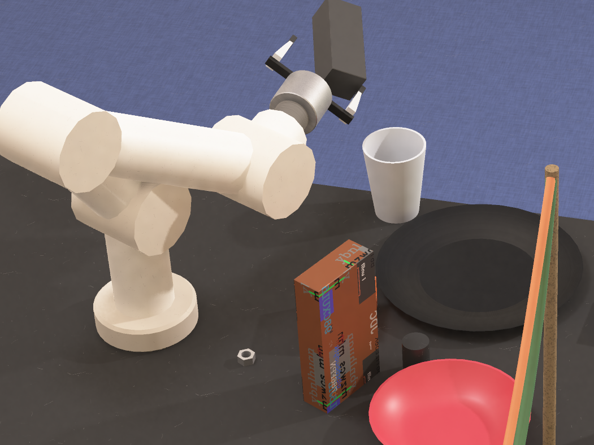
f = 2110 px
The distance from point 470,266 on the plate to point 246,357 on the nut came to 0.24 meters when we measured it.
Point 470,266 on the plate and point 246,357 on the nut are 0.24 meters apart.
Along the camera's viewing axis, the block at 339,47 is 2.04 meters out.
